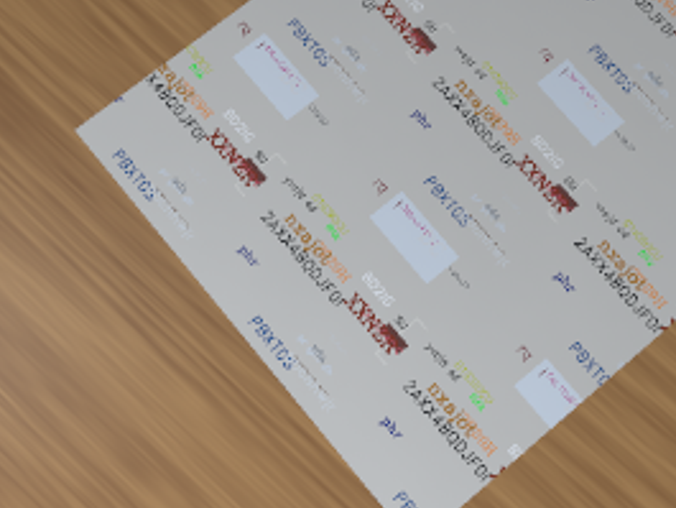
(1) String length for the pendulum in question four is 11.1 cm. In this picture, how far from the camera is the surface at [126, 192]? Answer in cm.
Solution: 37.8
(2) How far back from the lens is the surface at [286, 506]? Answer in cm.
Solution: 33.9
